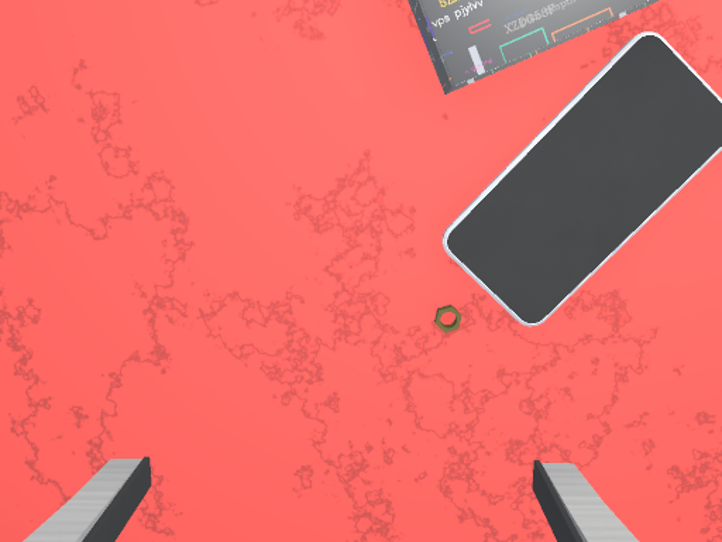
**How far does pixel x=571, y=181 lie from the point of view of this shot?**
Roughly 31 cm.

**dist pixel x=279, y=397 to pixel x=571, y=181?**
Just about 19.6 cm.

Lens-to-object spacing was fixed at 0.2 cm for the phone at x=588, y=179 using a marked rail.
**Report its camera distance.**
That 0.2 cm doesn't fit this picture. I'd estimate 31 cm.

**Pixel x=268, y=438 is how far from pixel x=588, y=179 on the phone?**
Roughly 22.4 cm.

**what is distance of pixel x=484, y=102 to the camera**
It's 31.3 cm away.

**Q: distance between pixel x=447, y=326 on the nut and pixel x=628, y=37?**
About 17.3 cm.

